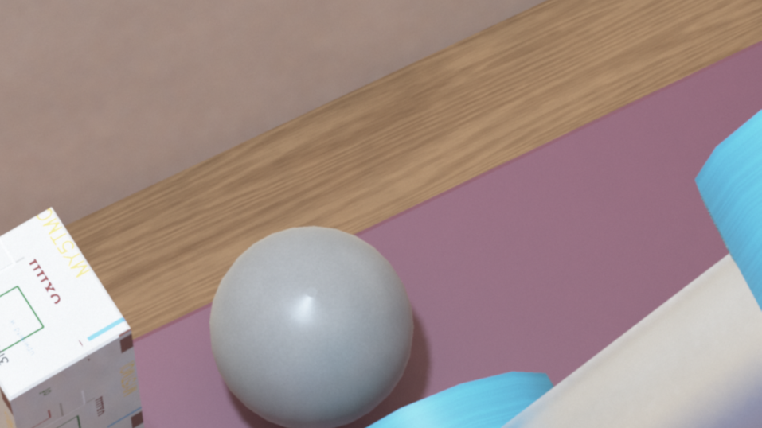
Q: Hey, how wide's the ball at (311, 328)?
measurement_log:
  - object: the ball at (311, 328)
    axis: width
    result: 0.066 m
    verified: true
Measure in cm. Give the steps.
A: True size ≈ 6.6 cm (as stated)
There's nothing to calculate: the width is 6.6 cm.
